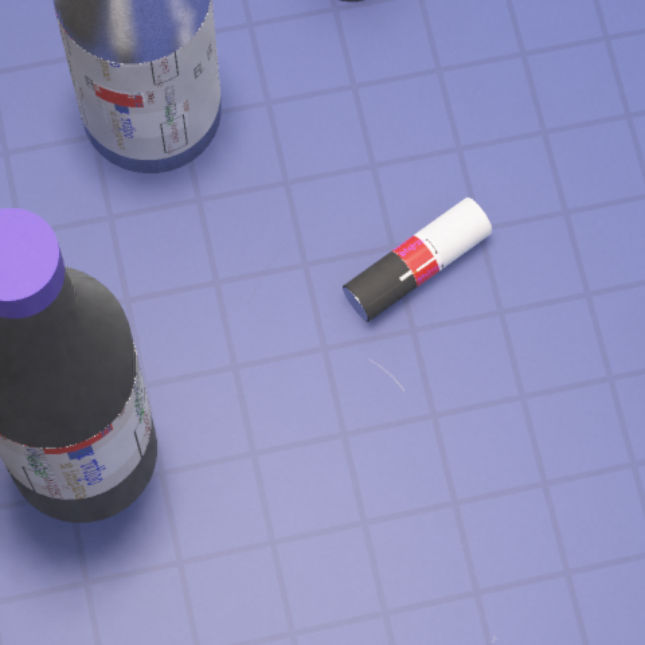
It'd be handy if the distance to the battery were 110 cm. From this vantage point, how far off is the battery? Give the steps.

True size ≈ 6.7 cm
Endpoints: (352, 306), (483, 212)
Apparent size = sqrt((483 - 352)^2 + (306 - 212)^2) = 161 px
Focal length ≈ 2190 px
Depth = focal length * true size / apparent size = 2190 * 6.7 / 161 = 91.1 cm
